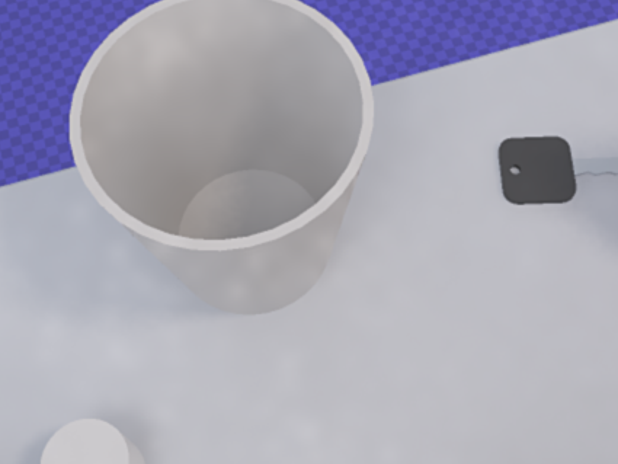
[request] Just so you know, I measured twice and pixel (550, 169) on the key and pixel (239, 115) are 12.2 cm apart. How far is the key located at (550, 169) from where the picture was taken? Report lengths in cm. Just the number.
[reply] 34.9
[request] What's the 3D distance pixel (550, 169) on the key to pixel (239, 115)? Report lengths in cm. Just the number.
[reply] 12.2
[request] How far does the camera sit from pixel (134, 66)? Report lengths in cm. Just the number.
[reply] 28.2
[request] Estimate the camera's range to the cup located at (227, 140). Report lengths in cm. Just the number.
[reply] 33.5
